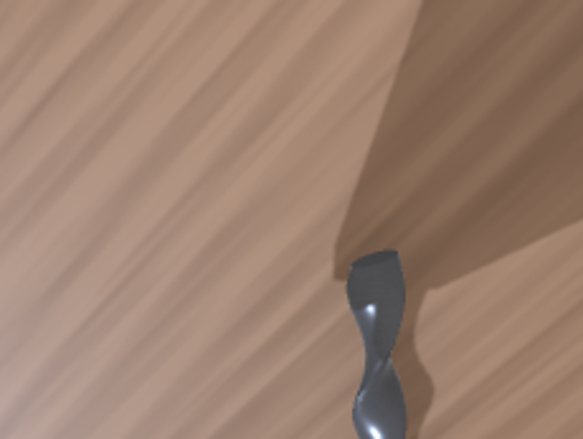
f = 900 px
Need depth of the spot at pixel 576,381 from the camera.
It's roughly 5.3 inches from the lens.
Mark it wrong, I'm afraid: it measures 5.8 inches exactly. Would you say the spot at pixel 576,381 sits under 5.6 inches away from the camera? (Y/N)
N.
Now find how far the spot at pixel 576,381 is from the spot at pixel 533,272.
0.8 inches
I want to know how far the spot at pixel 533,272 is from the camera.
That's 5.6 inches.
